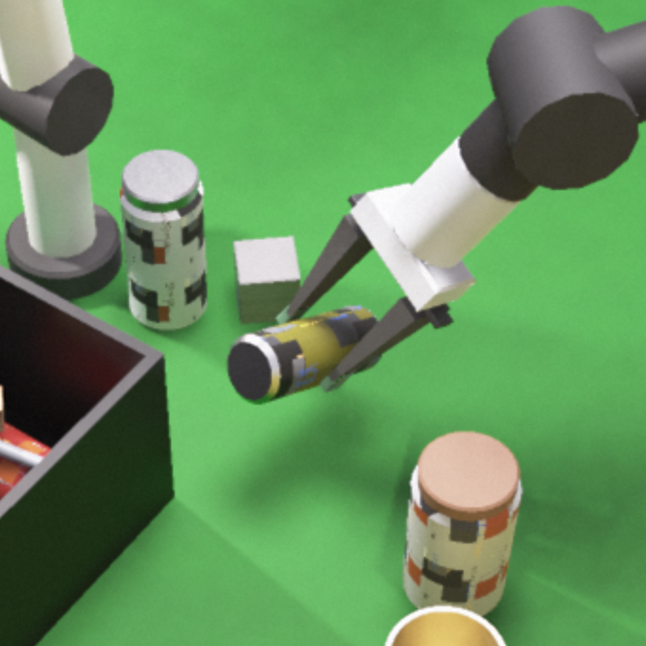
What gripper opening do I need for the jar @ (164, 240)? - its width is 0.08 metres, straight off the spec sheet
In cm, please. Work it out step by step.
True size: about 8.0 cm (as stated)
No estimate is needed, so the answer is 8.0 cm.
